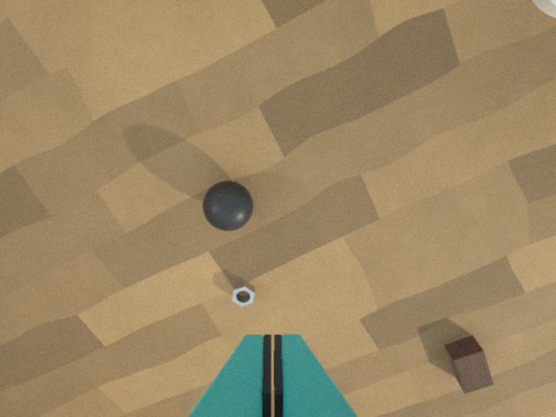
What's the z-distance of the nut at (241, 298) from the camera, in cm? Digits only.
35.6

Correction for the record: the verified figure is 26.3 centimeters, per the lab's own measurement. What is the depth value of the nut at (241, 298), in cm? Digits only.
26.3

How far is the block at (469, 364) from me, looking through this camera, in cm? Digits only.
27.4

